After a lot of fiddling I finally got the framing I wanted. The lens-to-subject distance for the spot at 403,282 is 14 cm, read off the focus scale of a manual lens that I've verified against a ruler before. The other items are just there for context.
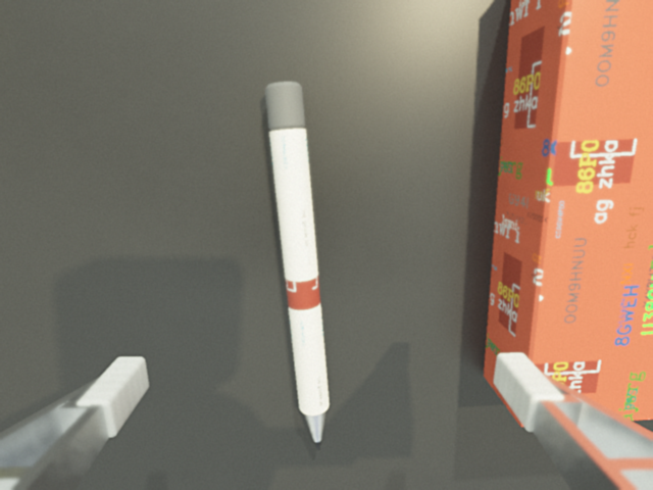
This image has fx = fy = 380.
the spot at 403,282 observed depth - 14 cm
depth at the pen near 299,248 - 12 cm
